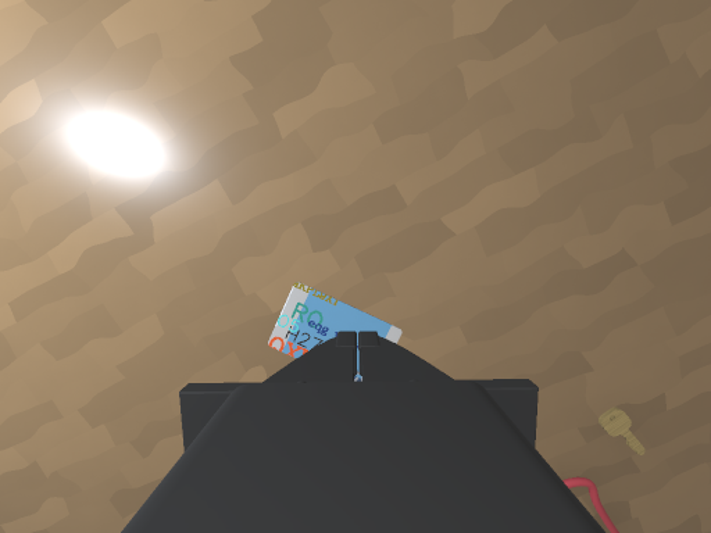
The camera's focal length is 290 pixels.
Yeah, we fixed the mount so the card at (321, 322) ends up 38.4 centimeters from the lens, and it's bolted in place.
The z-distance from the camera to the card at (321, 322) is 38.4 centimeters.
